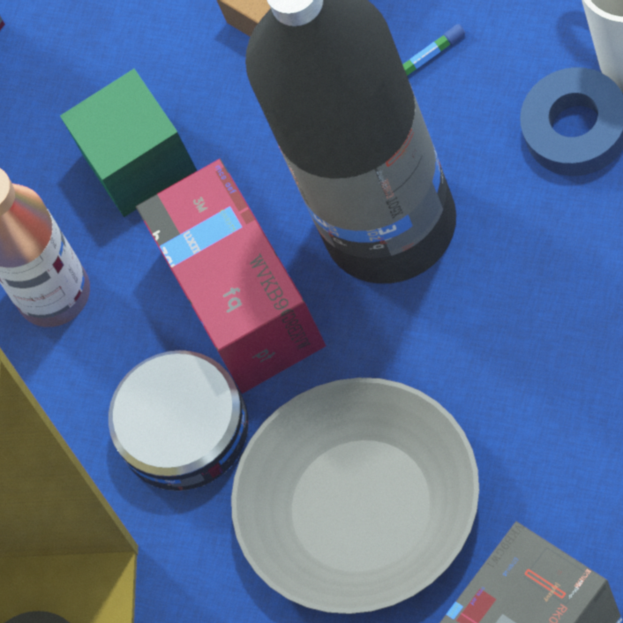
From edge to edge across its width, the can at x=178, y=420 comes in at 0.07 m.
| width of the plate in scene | 0.13 m |
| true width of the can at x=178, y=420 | 0.07 m |
